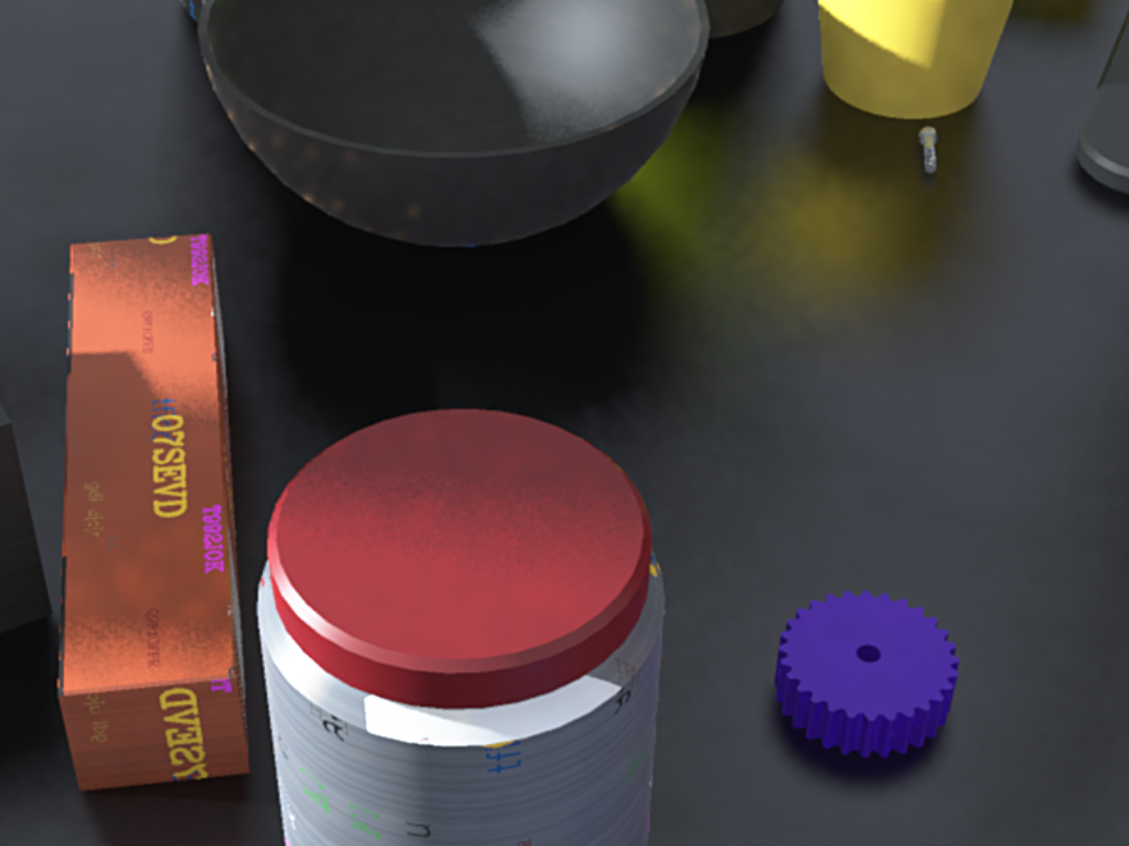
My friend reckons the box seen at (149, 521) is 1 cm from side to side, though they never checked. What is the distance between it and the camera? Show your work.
Actual size ≈ 4.4 cm
Edges: (64, 517), (231, 507)
Apparent size = sqrt((231 - 64)^2 + (517 - 507)^2) = 167 px
Focal length ≈ 2070 px
Distance = focal length * actual size / apparent size = 2070 * 4.4 / 167 = 54.5 cm
